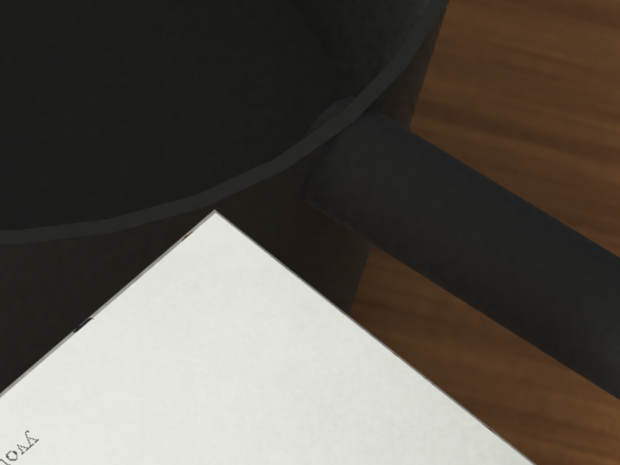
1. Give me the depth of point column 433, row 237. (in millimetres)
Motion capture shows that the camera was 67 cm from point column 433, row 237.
670 mm
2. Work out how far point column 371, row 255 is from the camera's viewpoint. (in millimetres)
842 mm
